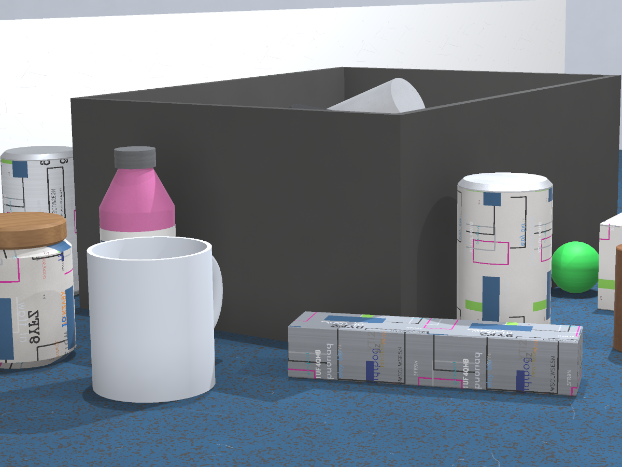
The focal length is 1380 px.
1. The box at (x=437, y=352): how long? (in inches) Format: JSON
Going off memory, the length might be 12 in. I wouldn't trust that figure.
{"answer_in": 7.5}
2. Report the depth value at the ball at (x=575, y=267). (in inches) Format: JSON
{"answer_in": 44.5}
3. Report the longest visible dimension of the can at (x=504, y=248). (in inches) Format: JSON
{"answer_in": 4.2}
